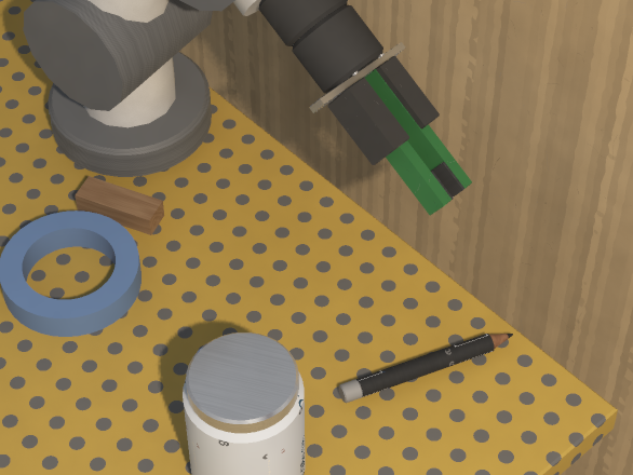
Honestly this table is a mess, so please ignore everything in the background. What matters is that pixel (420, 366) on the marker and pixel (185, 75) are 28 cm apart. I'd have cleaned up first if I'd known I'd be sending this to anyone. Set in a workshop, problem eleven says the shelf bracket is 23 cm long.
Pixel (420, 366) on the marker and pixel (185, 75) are 28 cm apart.
